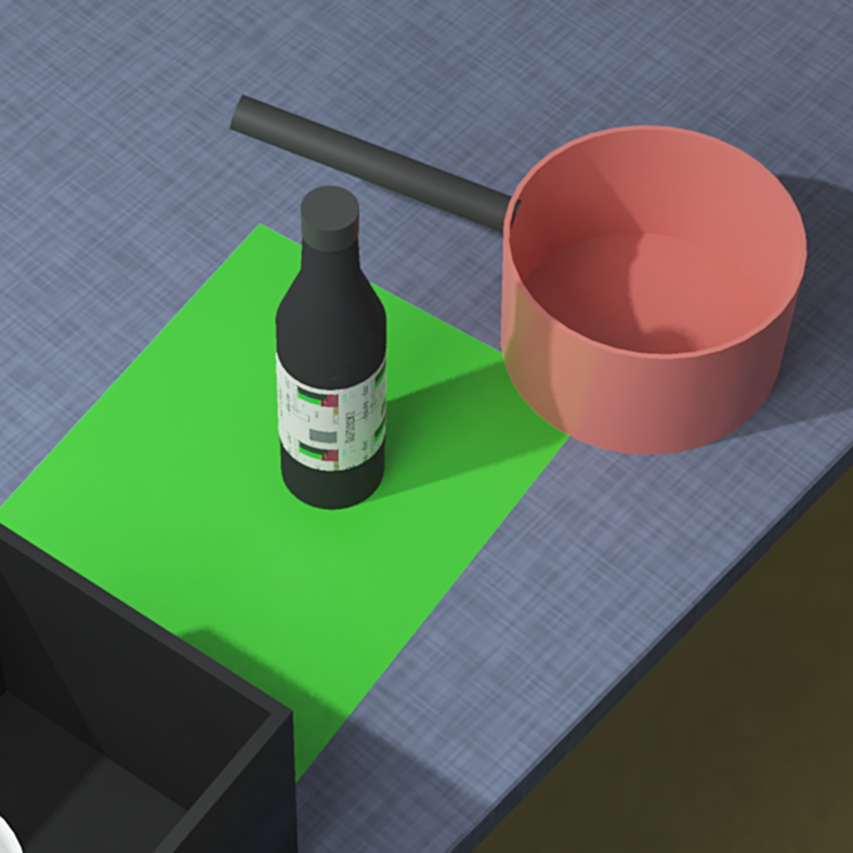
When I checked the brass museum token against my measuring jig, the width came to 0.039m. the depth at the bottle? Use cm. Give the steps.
Real size ≈ 5.8 cm
Endpoints: (276, 347), (385, 347)
Apparent size = 385 − 276 = 109 px
Focal length ≈ 2790 px
Distance = focal length × real size / apparent size = 2790 × 5.8 / 109 = 148.5 cm
